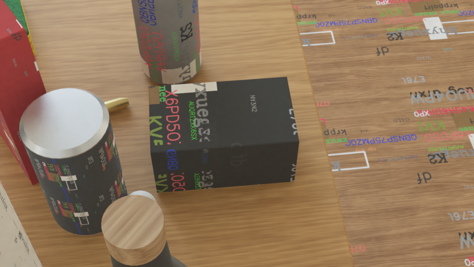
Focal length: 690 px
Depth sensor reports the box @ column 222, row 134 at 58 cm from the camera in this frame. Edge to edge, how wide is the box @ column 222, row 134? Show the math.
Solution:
Distance from the camera ≈ 58.0 cm (given)
Opposite edges: (150, 139), (296, 129)
Apparent size = sqrt((296 - 150)^2 + (139 - 129)^2) = 146 px
Physical size = distance from the camera * apparent size / focal length = 58.0 * 146 / 690 = 12.3 cm
